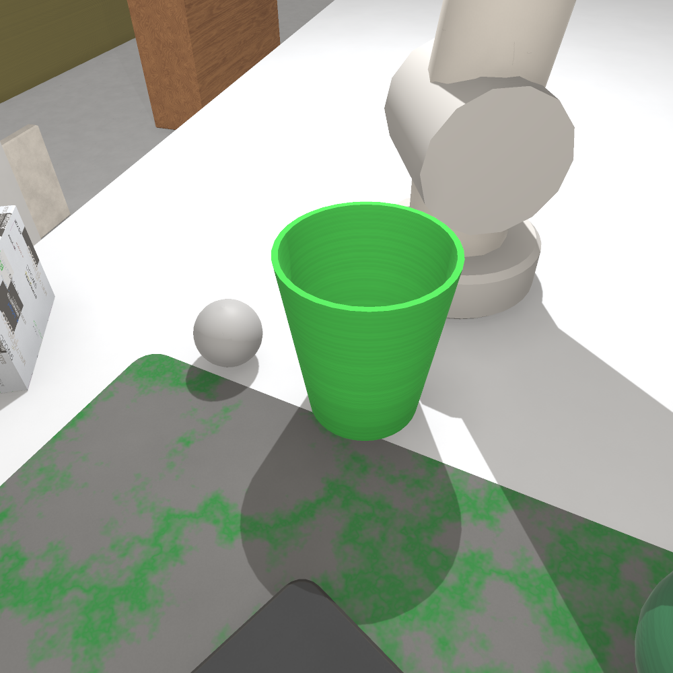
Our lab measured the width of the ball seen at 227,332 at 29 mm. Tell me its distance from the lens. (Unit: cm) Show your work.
Actual size = 2.9 cm (as stated)
Edges: (203, 308), (251, 356)
Size in the image = sqrt((251 - 203)^2 + (356 - 308)^2) = 68 px
Focal length ≈ 580 px
Depth = focal length * actual size / size in the image = 580 * 2.9 / 68 = 24.7 cm
